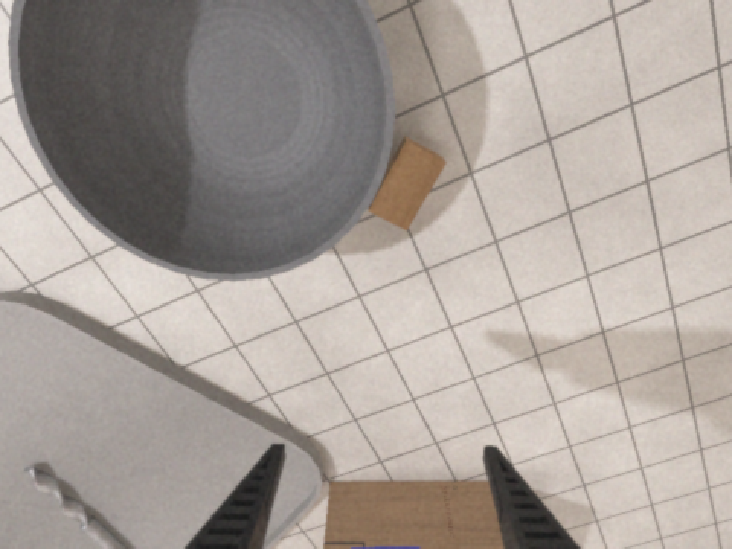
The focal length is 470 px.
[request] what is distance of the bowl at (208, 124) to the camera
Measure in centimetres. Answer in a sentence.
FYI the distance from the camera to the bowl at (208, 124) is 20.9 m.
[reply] I think there's been a mix-up: it looks like 20.9 cm, not 20.9 m.
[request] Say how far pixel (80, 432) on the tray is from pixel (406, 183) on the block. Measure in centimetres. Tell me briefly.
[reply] About 24.4 cm apart.
